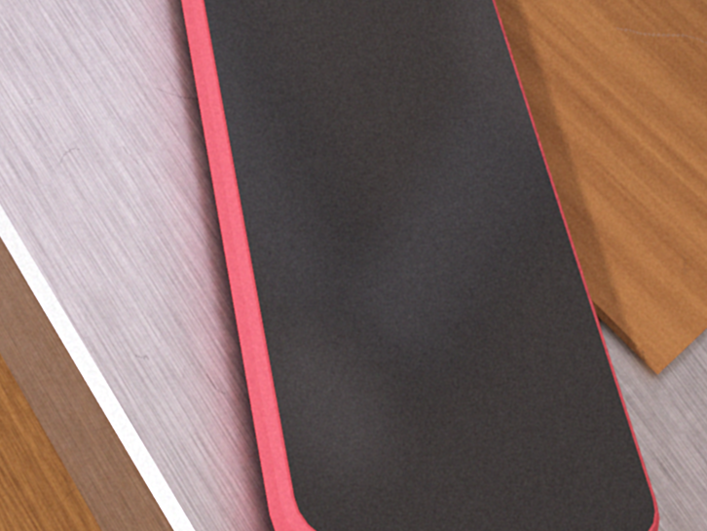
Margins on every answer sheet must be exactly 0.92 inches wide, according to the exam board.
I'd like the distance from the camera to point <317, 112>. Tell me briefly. Somewhere near 12.5 inches.
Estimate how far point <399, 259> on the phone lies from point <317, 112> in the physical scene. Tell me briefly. About 1.5 inches, straight-line.
